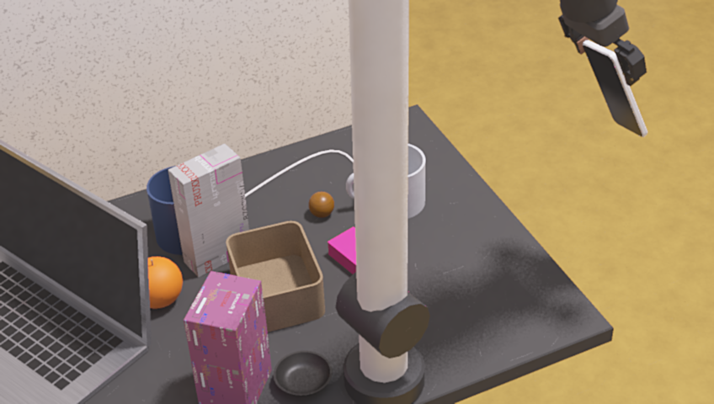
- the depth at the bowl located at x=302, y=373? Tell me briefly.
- Maybe 5.4 ft.
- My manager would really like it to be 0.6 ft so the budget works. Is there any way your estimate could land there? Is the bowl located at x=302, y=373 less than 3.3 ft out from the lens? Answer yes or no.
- No
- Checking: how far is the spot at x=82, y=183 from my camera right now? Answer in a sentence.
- The depth is 7.1 ft.
